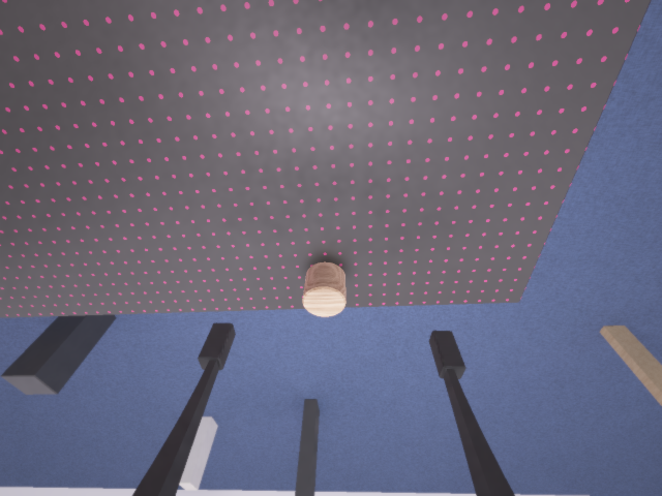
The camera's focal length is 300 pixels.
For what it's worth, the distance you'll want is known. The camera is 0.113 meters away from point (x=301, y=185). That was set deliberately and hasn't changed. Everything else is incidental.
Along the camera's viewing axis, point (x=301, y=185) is 0.113 meters out.
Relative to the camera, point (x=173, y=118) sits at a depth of 0.1 meters.
